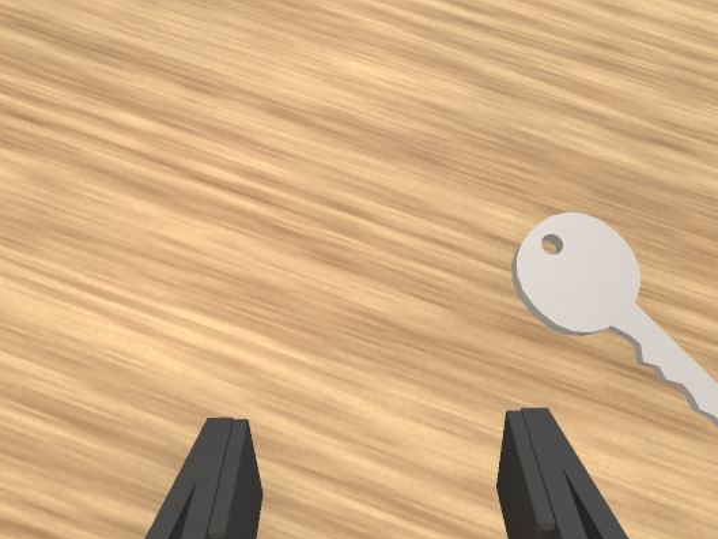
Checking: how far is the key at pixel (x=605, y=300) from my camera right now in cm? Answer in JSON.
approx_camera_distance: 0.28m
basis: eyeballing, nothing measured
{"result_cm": 10.6}
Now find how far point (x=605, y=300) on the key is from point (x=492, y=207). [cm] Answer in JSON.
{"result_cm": 2.6}
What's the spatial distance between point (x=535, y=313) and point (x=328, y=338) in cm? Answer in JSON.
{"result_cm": 3.7}
